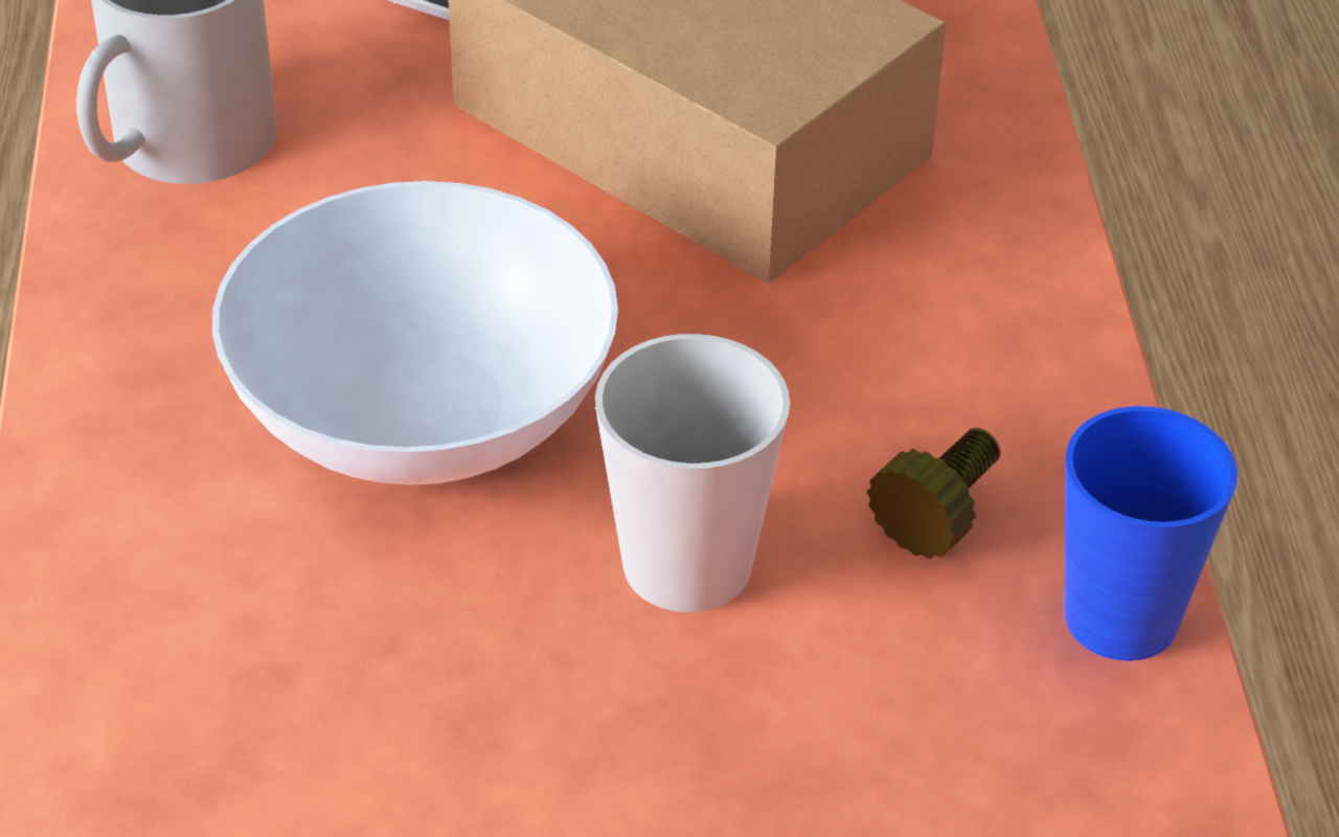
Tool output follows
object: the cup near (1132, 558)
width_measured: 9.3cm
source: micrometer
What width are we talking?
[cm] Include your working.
True span: about 9.3 cm (your figure)
No estimate is needed, so the answer is 9.3 cm.
